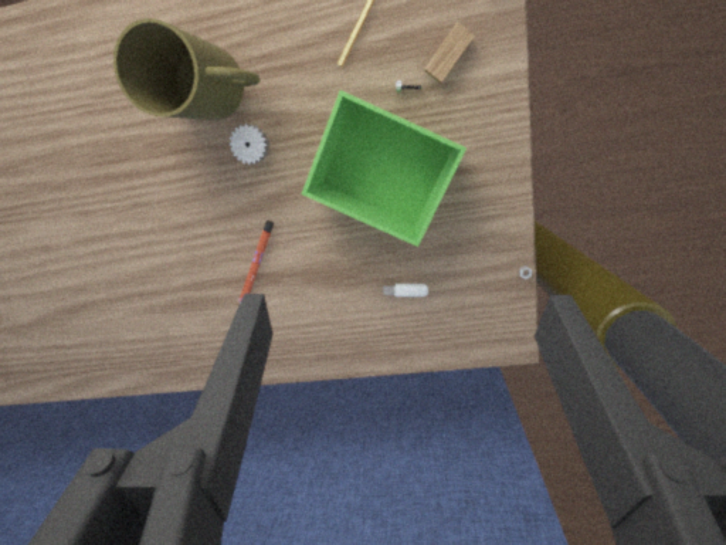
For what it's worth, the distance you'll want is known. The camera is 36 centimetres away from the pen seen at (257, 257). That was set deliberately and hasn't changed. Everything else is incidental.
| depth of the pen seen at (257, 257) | 36 centimetres. |
